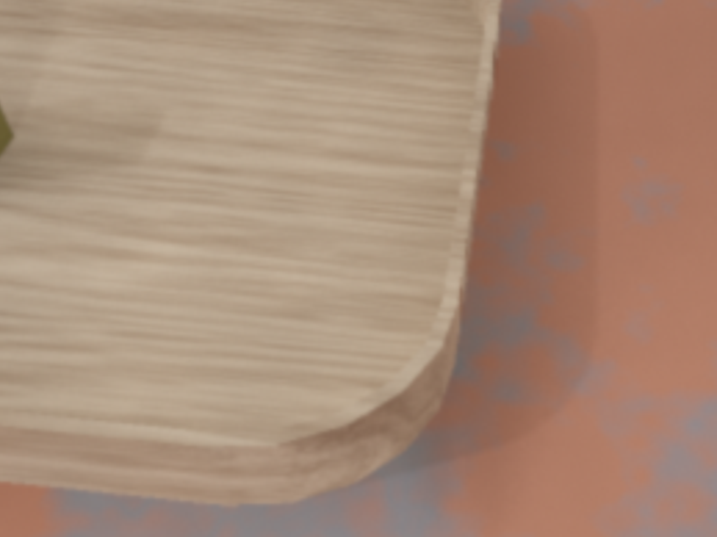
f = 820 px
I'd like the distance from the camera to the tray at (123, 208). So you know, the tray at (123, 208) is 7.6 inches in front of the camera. Based on your figure, 7.6 inches.
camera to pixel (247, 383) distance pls 6.1 inches from the camera.
